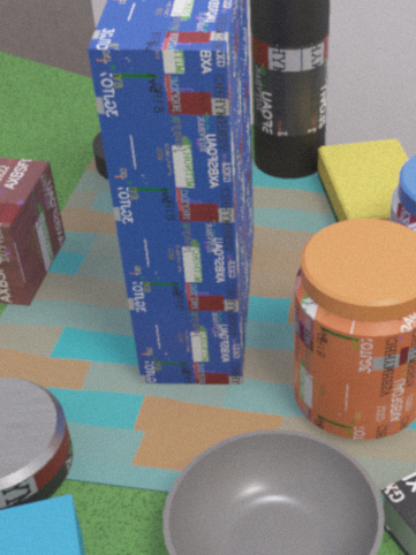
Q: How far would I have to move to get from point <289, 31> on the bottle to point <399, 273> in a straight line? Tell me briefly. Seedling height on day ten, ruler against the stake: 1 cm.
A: roughly 26 cm
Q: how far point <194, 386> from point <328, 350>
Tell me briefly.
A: Approximately 12 cm.
